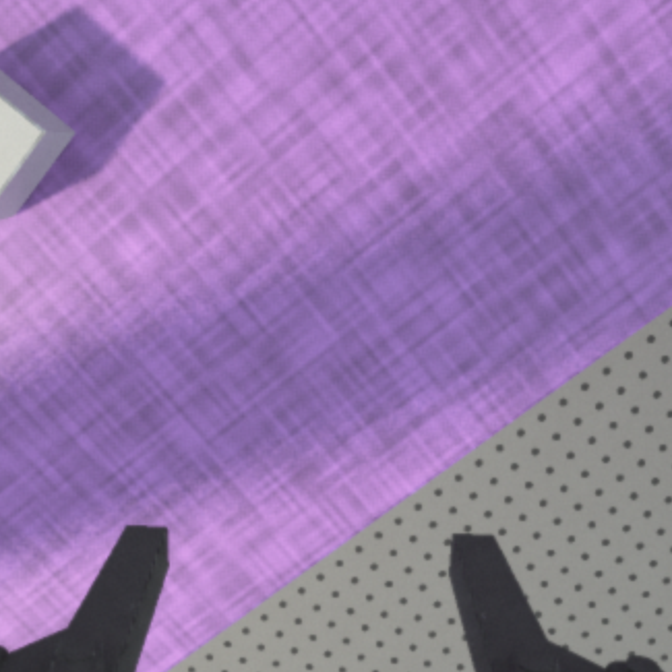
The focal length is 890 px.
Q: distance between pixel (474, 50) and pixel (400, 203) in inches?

2 in

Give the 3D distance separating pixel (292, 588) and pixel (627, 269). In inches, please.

37 in

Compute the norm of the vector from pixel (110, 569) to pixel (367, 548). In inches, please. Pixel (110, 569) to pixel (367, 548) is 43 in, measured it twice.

43 in

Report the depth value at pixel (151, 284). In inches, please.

12 in

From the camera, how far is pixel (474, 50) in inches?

12 in

